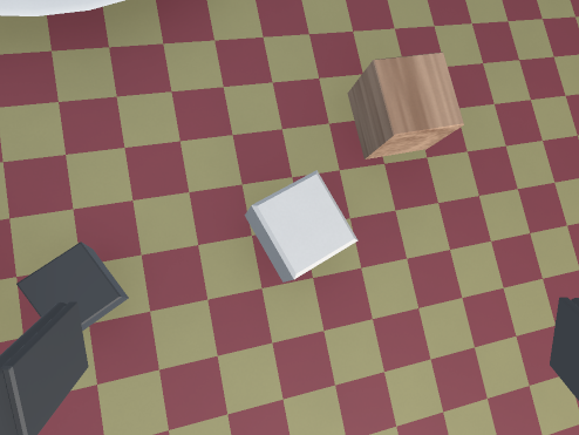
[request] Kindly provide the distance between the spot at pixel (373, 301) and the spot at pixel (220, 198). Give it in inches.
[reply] 2.9 inches
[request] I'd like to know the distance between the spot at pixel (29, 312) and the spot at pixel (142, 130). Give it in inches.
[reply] 3 inches
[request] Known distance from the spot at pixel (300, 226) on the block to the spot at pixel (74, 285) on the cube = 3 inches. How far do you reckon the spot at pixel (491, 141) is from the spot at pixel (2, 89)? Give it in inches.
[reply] 8.1 inches
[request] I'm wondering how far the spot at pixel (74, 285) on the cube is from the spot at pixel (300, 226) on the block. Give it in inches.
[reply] 3 inches
